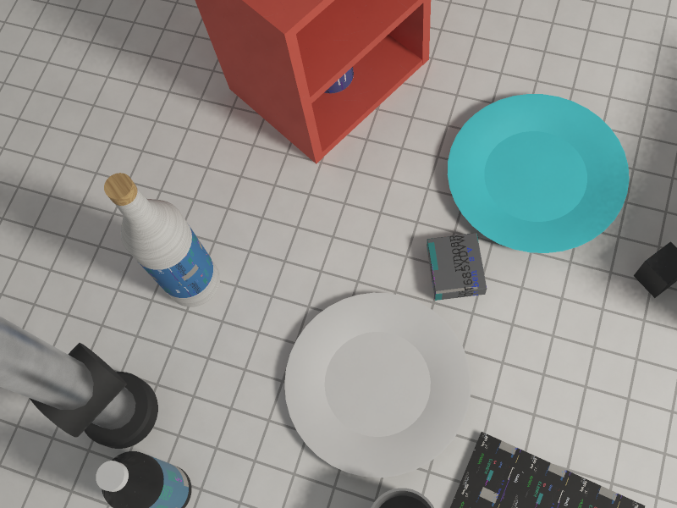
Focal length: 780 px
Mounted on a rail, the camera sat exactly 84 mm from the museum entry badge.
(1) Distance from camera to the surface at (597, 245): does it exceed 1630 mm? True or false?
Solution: false
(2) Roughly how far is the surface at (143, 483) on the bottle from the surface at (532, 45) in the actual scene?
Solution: approx. 827 mm
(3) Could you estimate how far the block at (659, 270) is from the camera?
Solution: approx. 982 mm
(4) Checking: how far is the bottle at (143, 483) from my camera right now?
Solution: approx. 842 mm
